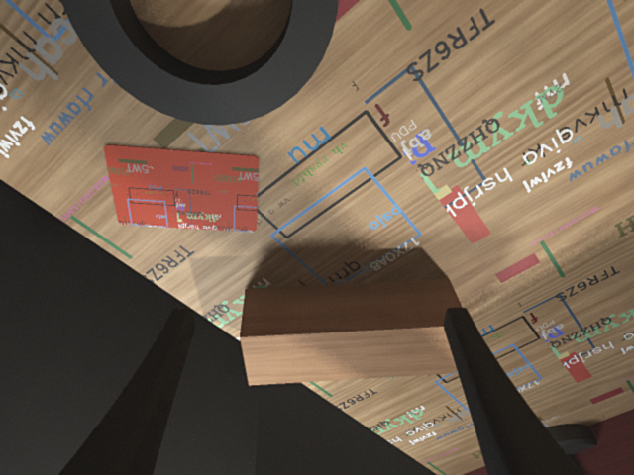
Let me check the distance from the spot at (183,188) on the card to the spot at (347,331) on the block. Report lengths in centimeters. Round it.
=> 13cm.
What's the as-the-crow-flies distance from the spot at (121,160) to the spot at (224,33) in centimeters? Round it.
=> 9cm.
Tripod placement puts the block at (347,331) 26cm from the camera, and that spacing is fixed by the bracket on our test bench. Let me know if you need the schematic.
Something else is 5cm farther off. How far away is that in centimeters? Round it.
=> 31cm.
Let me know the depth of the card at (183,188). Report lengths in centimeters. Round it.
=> 24cm.
